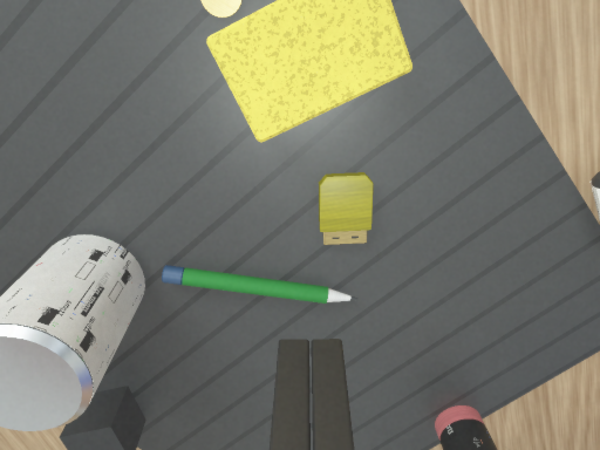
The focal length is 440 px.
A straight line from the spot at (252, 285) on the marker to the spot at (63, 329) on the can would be 13 cm long.
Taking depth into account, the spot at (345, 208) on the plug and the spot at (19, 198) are 22 cm apart.
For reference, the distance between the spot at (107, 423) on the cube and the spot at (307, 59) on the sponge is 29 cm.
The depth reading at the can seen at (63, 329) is 22 cm.
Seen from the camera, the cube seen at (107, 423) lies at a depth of 32 cm.
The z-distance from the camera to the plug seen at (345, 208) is 29 cm.
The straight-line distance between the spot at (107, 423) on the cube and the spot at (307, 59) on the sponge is 29 cm.
